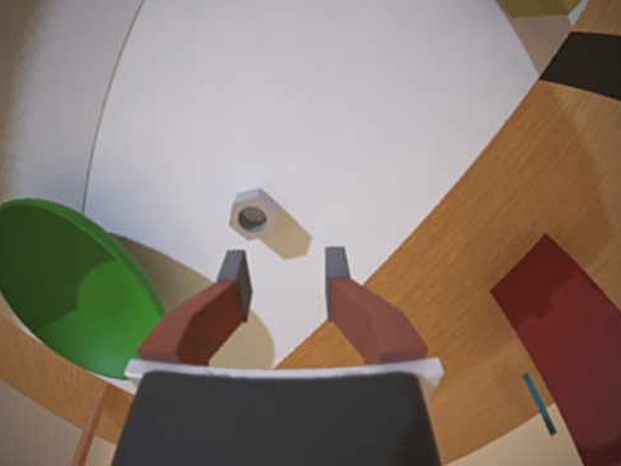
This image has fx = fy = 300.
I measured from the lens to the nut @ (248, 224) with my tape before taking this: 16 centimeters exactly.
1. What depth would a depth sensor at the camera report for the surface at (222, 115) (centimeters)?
13.4 centimeters
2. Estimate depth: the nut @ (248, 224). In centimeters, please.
16 centimeters
